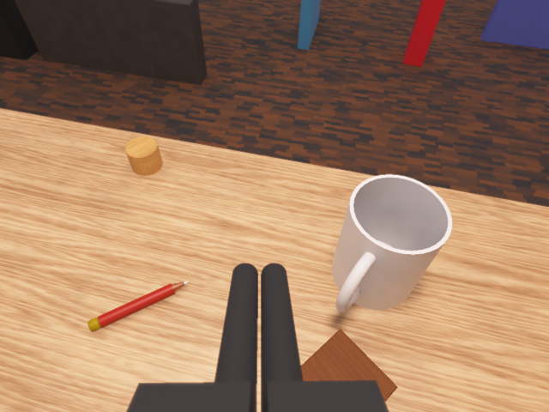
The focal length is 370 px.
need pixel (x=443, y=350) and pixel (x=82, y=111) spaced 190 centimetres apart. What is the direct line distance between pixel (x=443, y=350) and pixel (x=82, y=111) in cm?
~186.1 centimetres.
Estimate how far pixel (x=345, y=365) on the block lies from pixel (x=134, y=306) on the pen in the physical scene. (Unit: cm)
~19.2 centimetres.
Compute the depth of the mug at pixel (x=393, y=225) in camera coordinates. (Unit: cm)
~37.1 centimetres.
